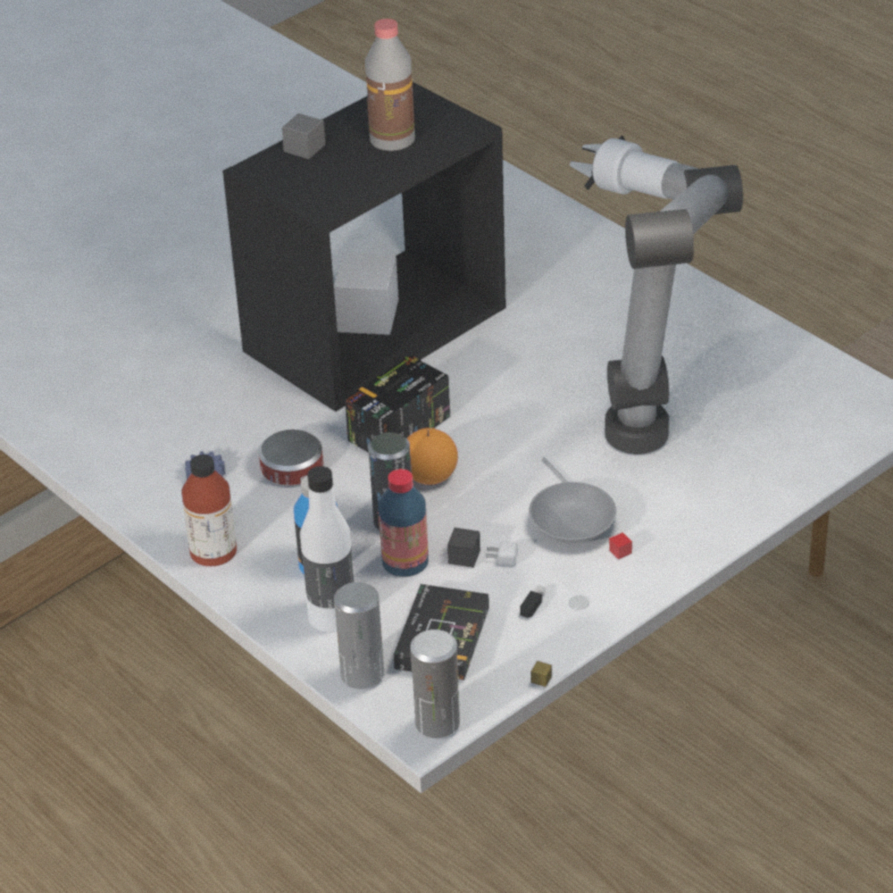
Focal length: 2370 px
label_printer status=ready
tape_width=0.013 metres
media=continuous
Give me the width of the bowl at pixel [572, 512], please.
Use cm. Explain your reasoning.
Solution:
Distance ~ 305.1 cm
Edges: (529, 512), (615, 512)
Apparent size = 615 - 529 = 86 px
Actual size = distance * apparent size / focal length = 305.1 * 86 / 2370 = 11.1 cm
